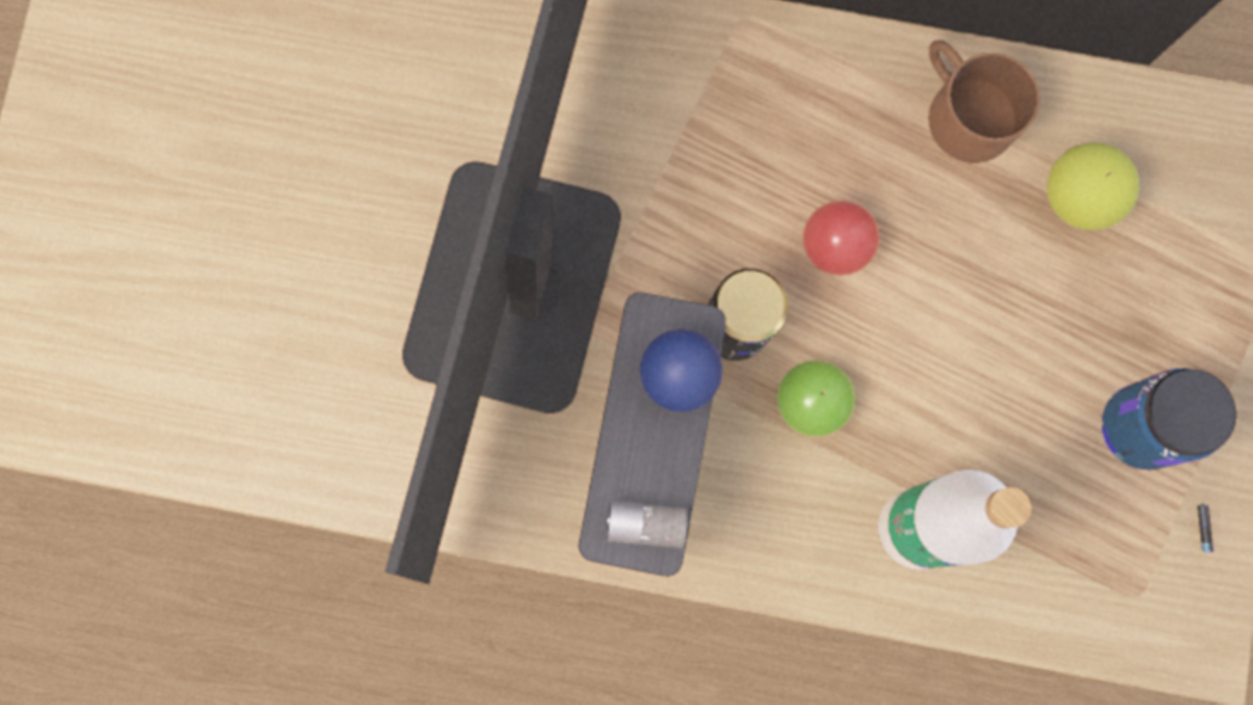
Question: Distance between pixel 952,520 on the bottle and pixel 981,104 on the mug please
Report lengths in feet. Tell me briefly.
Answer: Approximately 1.6 feet.

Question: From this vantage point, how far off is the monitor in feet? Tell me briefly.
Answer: Roughly 4.4 feet.

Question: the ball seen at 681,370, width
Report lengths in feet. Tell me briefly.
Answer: Approximately 0.2 feet.

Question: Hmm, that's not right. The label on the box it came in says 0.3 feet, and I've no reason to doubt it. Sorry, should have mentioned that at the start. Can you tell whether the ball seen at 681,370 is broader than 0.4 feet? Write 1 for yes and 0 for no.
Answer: 0

